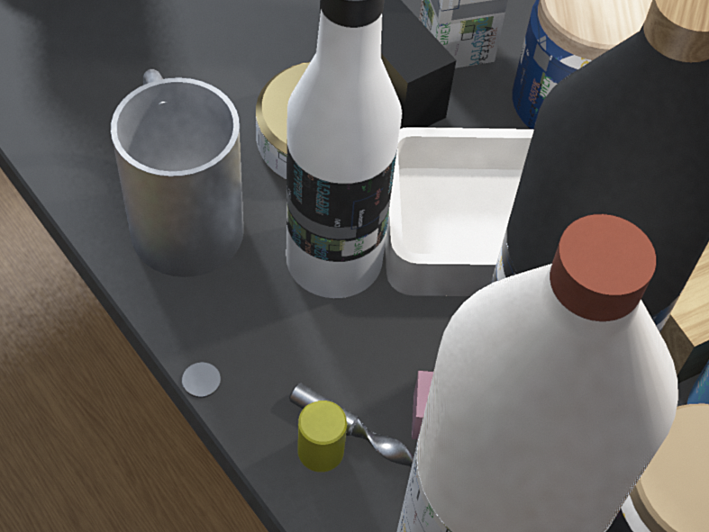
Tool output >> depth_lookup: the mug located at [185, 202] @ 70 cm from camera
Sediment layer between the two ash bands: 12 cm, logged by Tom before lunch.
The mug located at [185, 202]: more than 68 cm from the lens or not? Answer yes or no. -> Yes
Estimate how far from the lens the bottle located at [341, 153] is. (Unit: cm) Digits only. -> 64
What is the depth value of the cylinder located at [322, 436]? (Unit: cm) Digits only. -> 66
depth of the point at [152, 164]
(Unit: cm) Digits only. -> 77
